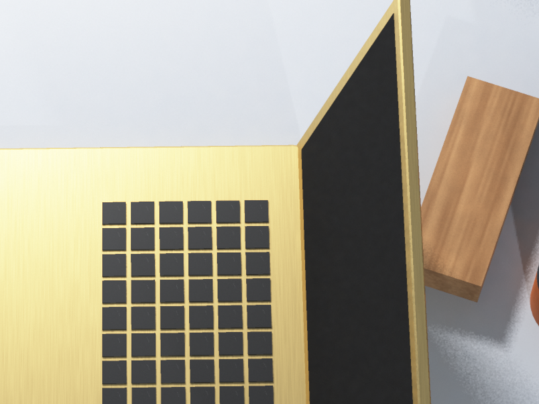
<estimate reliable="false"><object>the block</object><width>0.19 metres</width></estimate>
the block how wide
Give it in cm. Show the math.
Depth ≈ 180.5 cm
Edges: (432, 175), (511, 201)
Size in the image = sqrt((511 - 432)^2 + (201 - 175)^2) = 83 px
Focal length ≈ 2720 px
True size = depth * size in the image / focal length = 180.5 * 83 / 2720 = 5.5 cm
